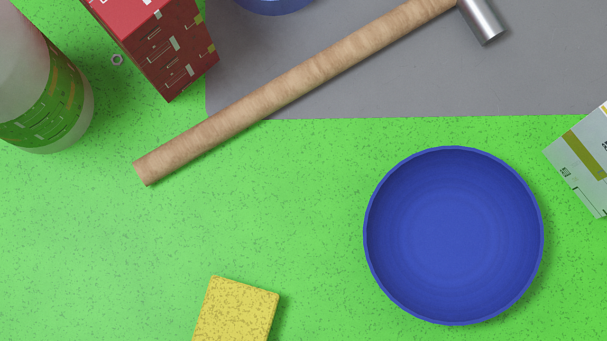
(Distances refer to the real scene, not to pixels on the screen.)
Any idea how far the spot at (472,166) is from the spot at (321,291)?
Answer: Approximately 6.6in.
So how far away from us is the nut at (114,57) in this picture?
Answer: Approximately 38.4in.
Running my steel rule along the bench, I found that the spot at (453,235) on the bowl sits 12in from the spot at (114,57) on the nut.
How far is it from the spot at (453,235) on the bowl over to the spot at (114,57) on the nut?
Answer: 12in.
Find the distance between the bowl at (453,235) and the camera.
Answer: Approximately 34in.
